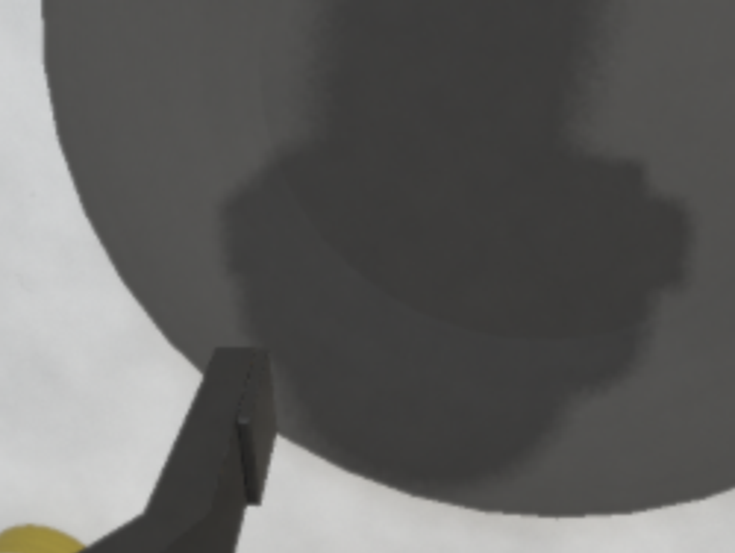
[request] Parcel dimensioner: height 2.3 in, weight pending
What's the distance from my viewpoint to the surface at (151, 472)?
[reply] Approximately 13.8 in.
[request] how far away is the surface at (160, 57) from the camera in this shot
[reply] Approximately 10.6 in.
